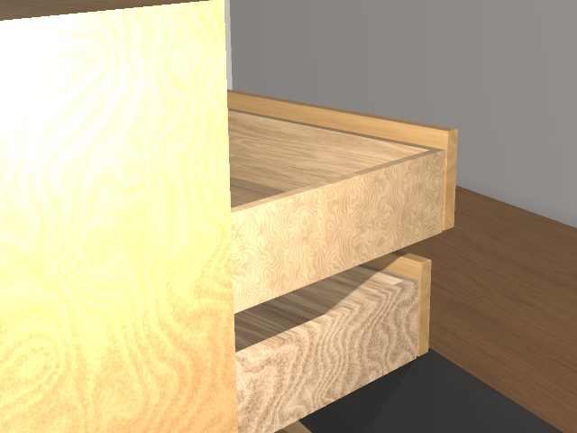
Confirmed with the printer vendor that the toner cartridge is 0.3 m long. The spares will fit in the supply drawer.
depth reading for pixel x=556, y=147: 3.66 m
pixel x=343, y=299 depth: 0.775 m
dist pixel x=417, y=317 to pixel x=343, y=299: 0.069 m
